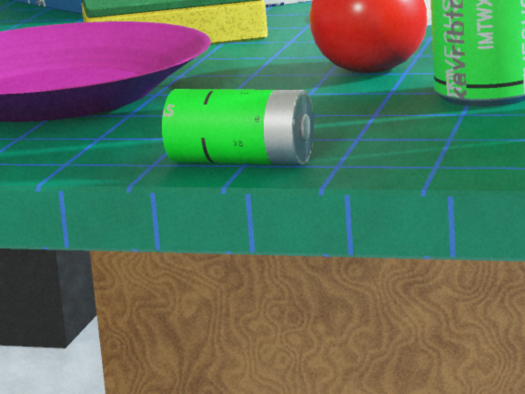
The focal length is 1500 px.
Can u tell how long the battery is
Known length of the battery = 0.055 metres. The longest visible dimension of the battery is 0.055 metres.
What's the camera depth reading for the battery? The range from the camera to the battery is 0.537 metres.
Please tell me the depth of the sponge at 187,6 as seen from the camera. The sponge at 187,6 is at a depth of 0.755 metres.
